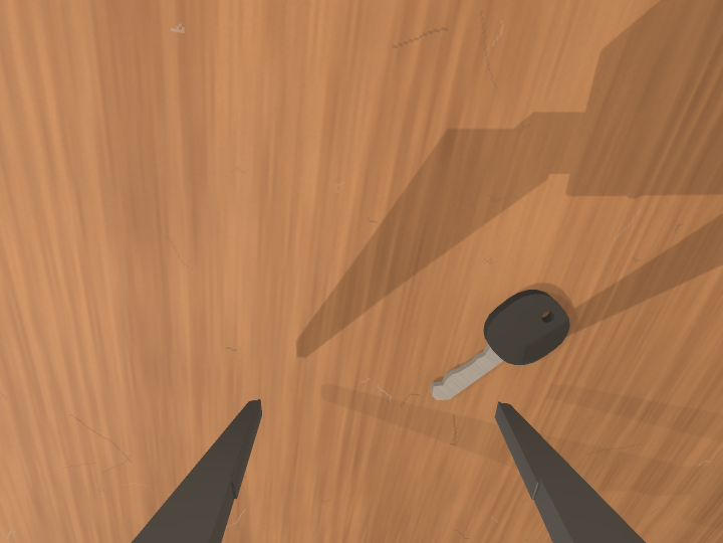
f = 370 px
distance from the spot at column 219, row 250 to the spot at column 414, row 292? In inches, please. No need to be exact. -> roughly 2 inches
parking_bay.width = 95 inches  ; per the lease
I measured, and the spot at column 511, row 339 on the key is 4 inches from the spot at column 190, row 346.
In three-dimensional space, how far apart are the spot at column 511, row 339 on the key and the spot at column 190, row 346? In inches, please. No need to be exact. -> 4 inches, going by the figure you gave.
